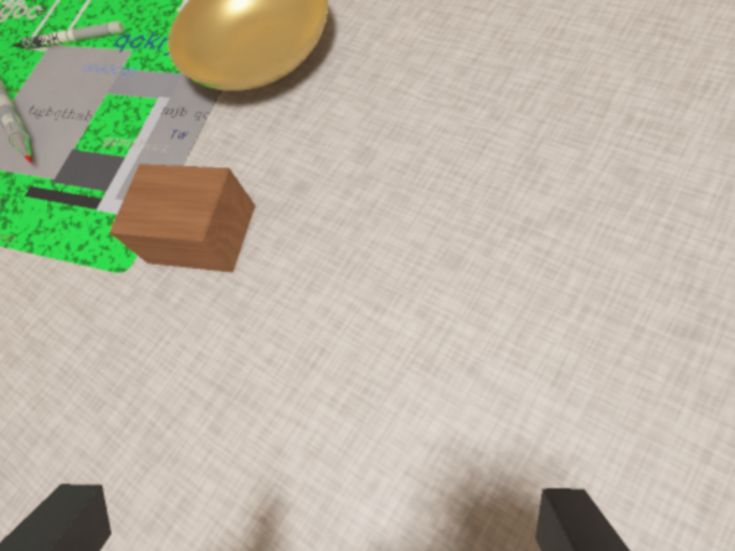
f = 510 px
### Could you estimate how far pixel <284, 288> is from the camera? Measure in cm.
28.6

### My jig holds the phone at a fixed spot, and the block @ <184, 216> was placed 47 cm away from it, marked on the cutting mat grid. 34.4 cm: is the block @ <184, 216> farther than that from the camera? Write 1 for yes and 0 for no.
1

